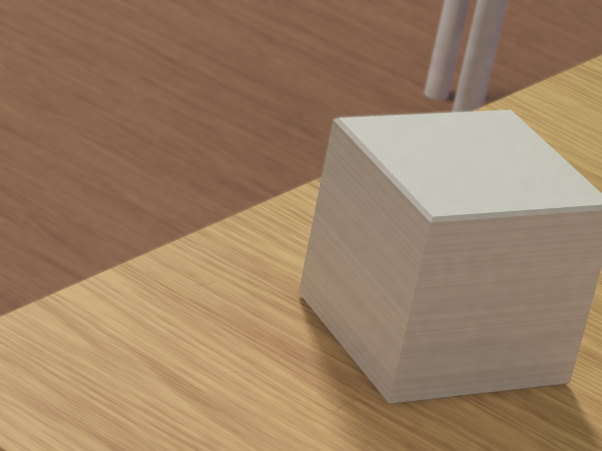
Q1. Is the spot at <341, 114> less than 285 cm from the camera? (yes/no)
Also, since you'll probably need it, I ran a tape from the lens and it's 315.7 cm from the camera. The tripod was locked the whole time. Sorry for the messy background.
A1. No

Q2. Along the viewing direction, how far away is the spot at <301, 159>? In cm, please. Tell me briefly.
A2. The depth is 300.9 cm.

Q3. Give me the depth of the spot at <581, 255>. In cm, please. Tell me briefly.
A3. The camera is 67.7 cm from the spot at <581, 255>.

